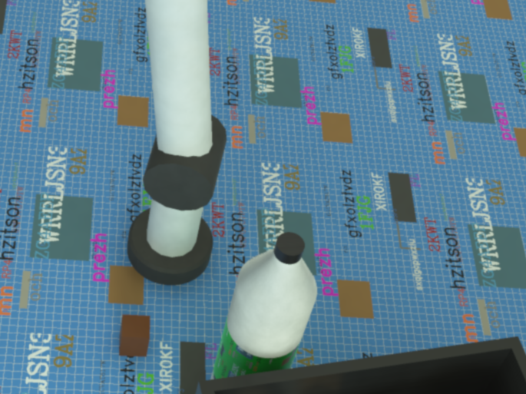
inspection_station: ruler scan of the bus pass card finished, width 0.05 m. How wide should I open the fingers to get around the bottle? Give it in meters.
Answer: About 0.09 m across.
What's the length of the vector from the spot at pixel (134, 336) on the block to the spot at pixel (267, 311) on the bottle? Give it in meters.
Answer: Close to 0.25 m.
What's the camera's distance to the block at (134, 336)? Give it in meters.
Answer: It's roughly 1.43 m from the lens.
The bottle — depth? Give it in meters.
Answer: Close to 1.25 m.
